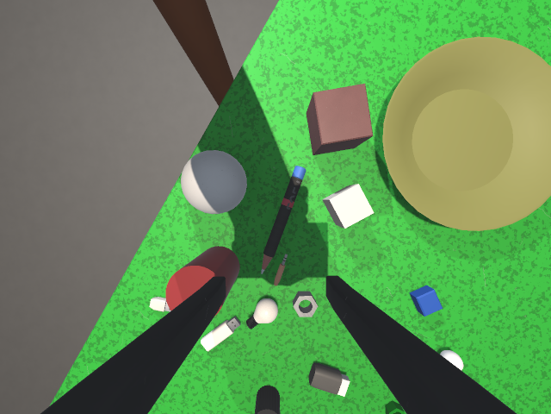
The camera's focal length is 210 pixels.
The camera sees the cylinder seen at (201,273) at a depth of 19 centimetres.
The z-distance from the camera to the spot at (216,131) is 26 centimetres.
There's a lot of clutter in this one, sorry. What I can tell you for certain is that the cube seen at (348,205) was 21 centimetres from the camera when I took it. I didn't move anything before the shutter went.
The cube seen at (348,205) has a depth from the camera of 21 centimetres.
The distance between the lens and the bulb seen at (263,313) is 22 centimetres.
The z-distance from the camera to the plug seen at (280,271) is 24 centimetres.
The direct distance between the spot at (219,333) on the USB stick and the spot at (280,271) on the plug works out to 10 centimetres.
